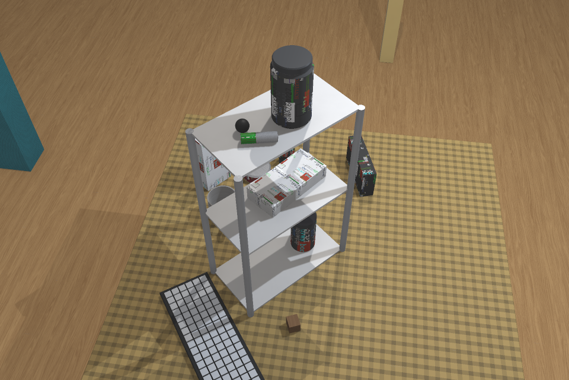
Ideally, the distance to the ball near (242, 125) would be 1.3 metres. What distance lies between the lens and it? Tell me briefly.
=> 1.067 metres.
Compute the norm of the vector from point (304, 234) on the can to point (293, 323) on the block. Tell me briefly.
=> Somewhere around 0.231 metres.
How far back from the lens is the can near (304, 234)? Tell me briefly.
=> Close to 1.434 metres.
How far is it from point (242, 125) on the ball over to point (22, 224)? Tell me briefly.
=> I get 1.812 metres.
